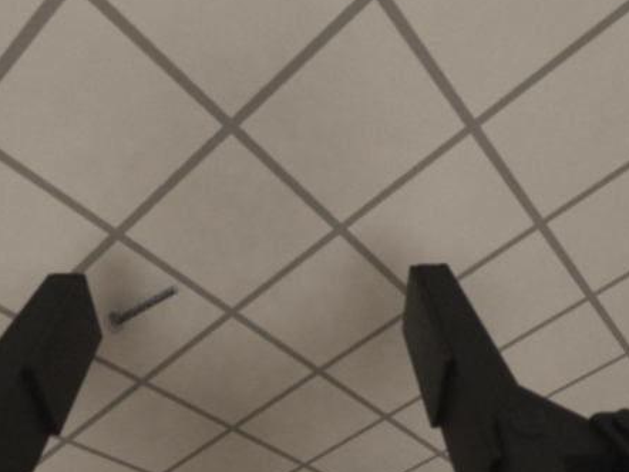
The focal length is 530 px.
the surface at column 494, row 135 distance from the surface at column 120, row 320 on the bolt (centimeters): 13
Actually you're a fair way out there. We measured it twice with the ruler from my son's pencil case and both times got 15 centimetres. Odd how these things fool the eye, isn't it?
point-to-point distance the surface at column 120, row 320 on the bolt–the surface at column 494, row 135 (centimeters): 15
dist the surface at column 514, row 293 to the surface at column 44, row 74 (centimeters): 20
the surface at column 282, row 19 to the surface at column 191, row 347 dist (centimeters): 13
